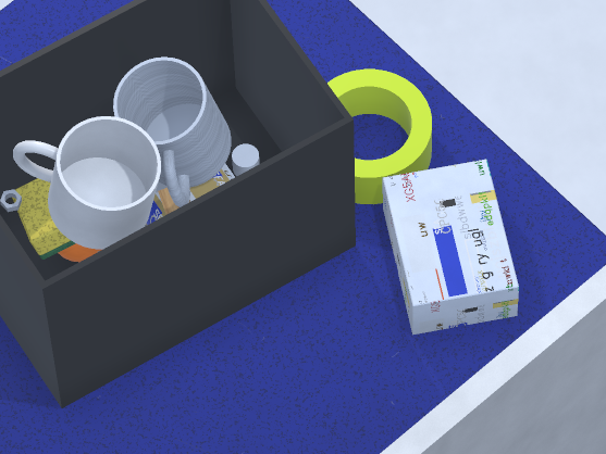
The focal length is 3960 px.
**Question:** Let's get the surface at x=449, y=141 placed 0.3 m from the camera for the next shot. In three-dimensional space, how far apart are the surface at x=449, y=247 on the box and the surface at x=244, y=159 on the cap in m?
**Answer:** 0.2

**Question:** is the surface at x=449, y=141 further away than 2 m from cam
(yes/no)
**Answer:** Yes.

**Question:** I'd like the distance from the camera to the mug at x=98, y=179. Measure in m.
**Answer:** 3.3

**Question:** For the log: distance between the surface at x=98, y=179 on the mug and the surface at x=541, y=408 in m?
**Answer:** 0.5

